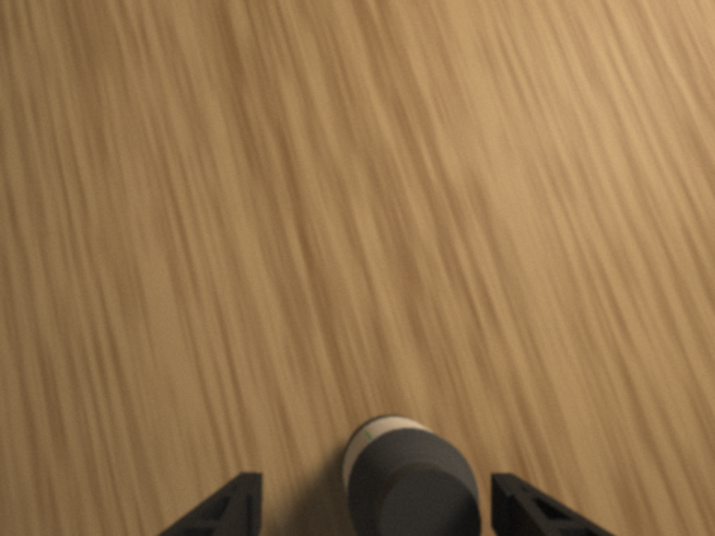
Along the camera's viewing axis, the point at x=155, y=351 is 24.3 centimetres out.
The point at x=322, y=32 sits 28.2 centimetres from the camera.
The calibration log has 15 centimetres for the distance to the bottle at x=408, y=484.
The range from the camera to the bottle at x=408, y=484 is 15 centimetres.
